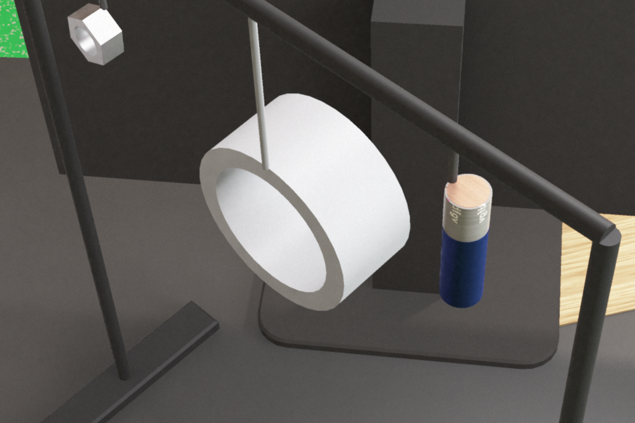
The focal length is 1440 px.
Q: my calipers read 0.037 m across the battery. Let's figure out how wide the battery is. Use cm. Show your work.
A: Physical size = 3.7 cm (from the question)
No estimate is needed, so the answer is 3.7 cm.
